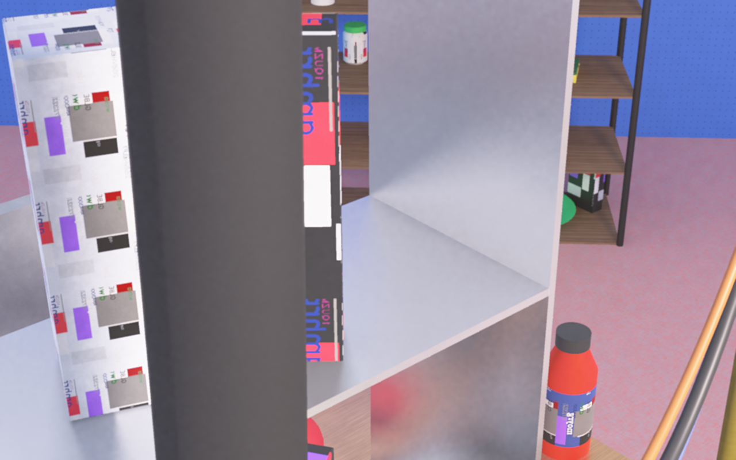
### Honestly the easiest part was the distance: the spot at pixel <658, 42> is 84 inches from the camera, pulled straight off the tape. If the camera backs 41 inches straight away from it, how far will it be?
That comes to 125 inches.

